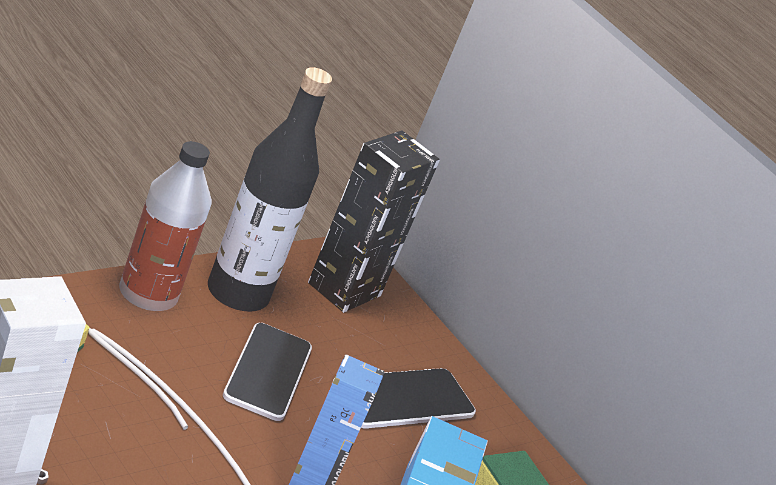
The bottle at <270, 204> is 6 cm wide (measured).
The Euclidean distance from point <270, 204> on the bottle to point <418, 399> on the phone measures 22 cm.
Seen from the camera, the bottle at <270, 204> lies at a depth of 140 cm.
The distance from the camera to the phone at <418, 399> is 144 cm.
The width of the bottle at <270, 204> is 6 cm.
